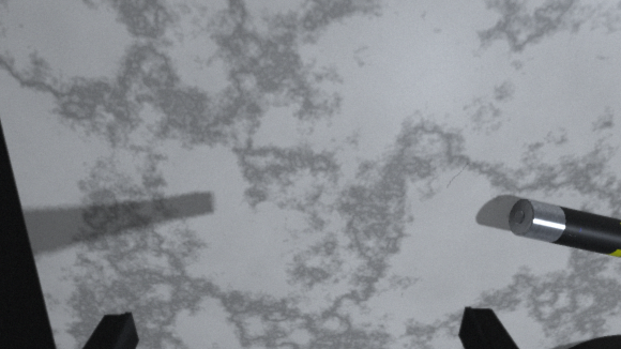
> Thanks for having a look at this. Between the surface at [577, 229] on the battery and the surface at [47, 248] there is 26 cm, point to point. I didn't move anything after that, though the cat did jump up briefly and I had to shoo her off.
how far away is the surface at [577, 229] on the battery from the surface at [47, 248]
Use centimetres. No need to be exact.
26
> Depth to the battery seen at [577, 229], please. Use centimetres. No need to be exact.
19
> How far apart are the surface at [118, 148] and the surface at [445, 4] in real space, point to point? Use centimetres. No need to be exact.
15
